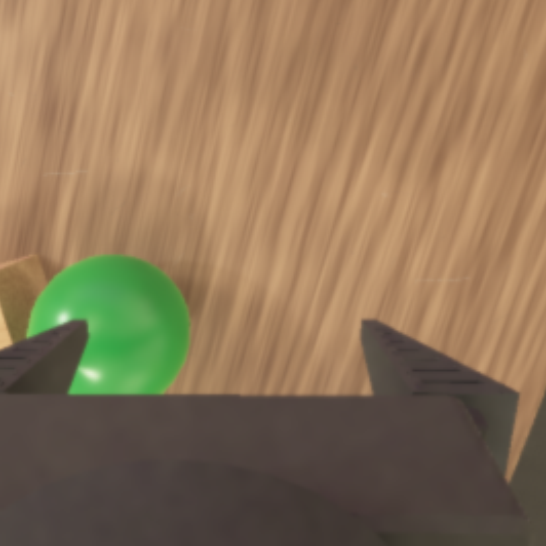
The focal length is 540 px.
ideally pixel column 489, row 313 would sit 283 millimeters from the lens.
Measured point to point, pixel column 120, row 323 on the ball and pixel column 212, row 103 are 89 millimeters apart.
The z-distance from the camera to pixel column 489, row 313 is 207 millimeters.
